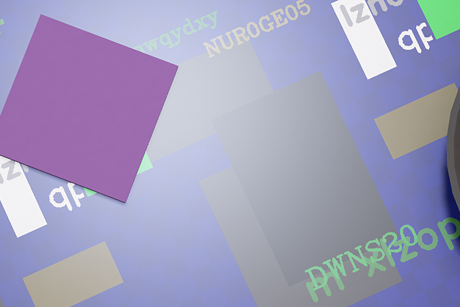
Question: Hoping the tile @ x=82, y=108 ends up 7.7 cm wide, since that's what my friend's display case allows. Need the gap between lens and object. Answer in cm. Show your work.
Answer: Real size ≈ 6.4 cm
Opposite edges: (14, 81), (151, 135)
Size in the image = √((151 − 14)² + (135 − 81)²) = 147 px
Focal length ≈ 2130 px
Distance from the camera = focal length × real size ÷ size in the image = 2130 × 6.4 ÷ 147 = 92.7 cm
